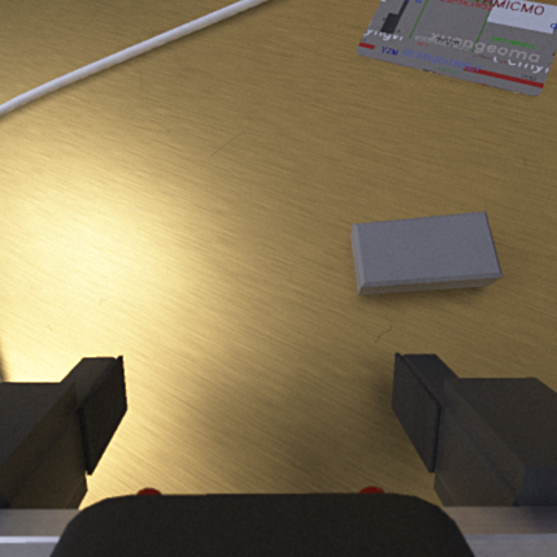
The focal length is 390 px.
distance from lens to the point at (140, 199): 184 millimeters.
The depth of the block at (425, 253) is 146 millimeters.
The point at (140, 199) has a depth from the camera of 184 millimeters.
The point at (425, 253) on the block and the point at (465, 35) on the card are 123 millimeters apart.
